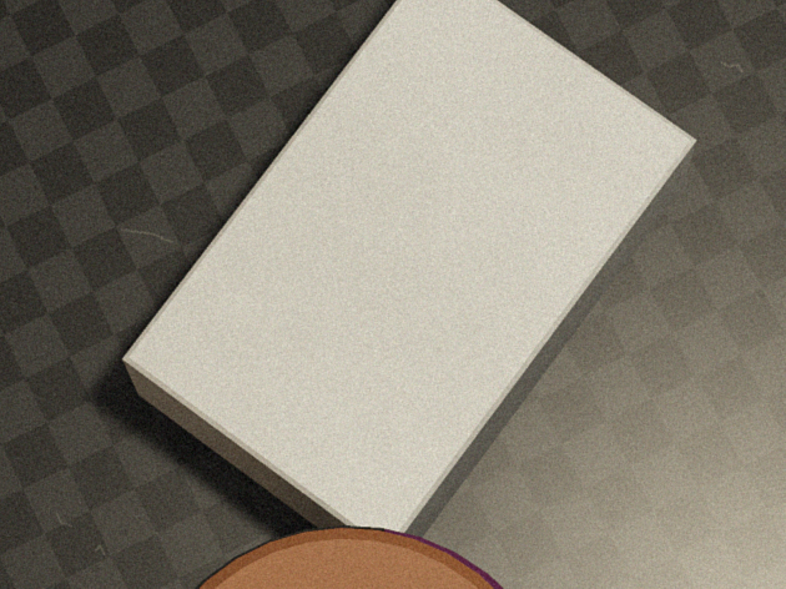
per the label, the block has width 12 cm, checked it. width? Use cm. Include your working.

Actual span: about 12.0 cm (as stated)
Answer: 12.0 cm
